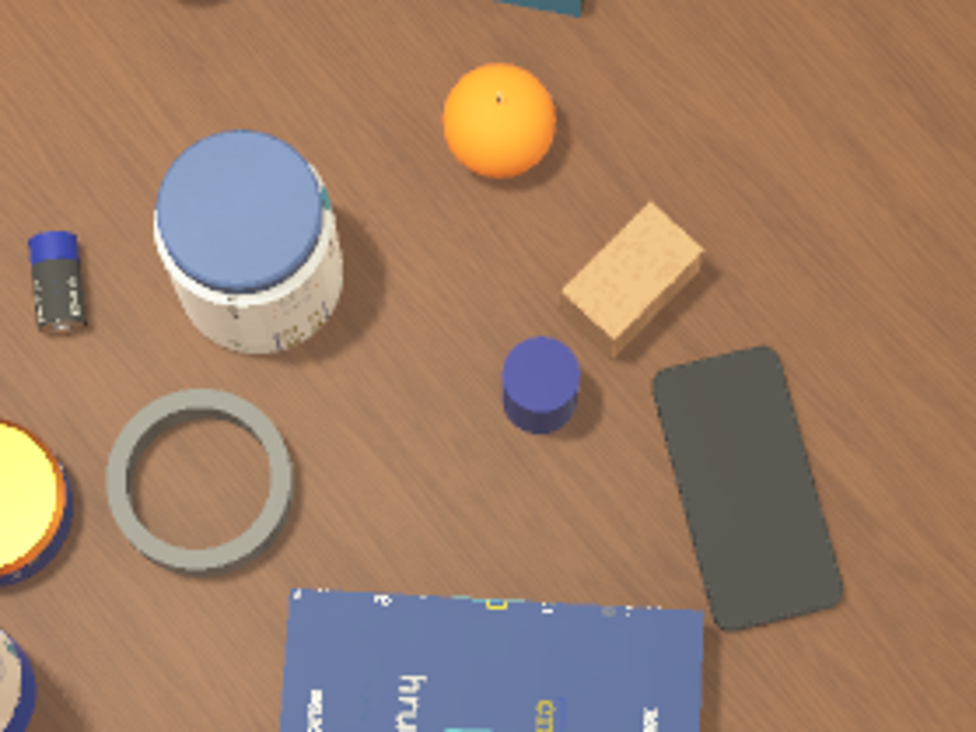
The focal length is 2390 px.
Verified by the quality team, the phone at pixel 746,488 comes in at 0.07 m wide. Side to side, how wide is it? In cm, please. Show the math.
Physical size ~ 7.0 cm, as given
No estimate is needed, so the answer is 7.0 cm.
